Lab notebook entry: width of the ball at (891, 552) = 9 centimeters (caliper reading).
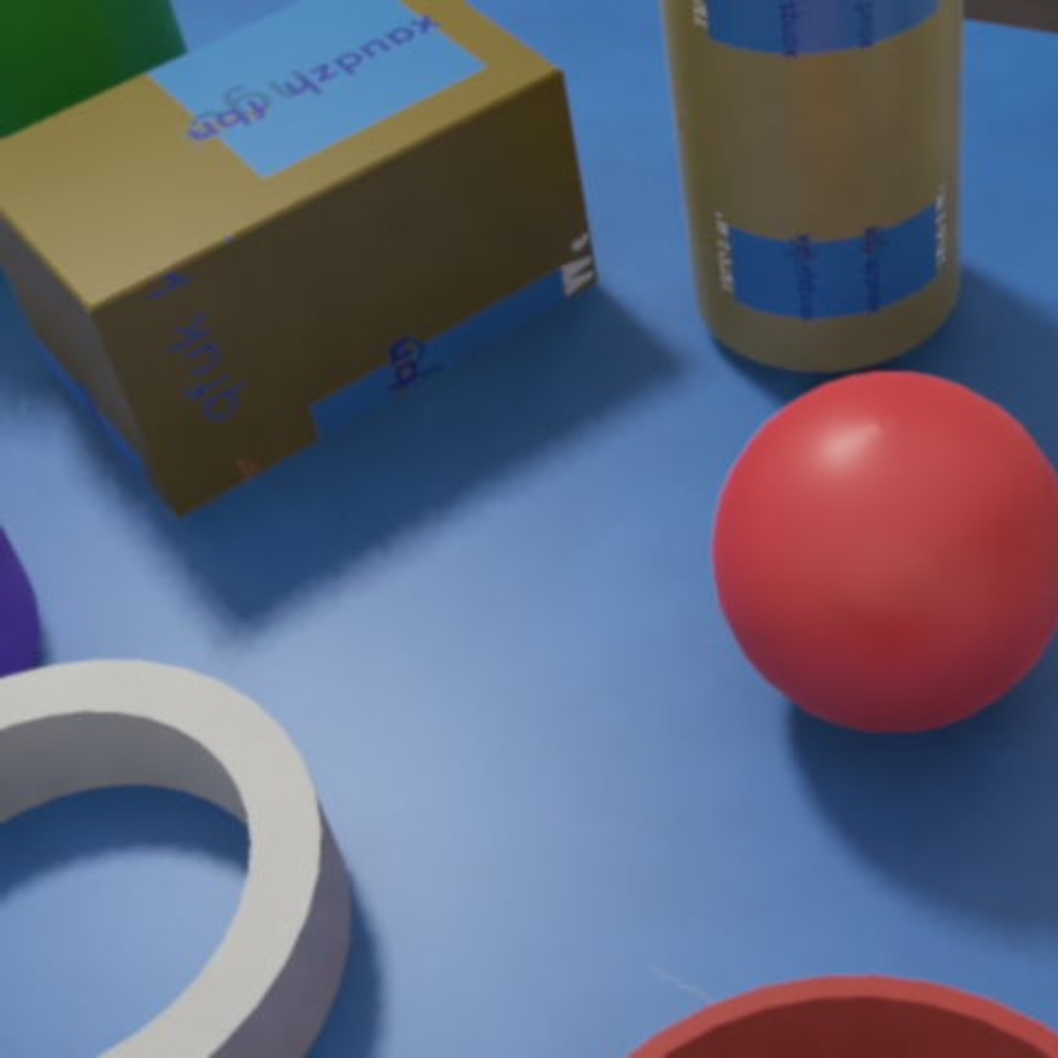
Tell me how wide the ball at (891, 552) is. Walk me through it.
Real size ≈ 9.0 cm (from the question)
Answer: 9.0 cm
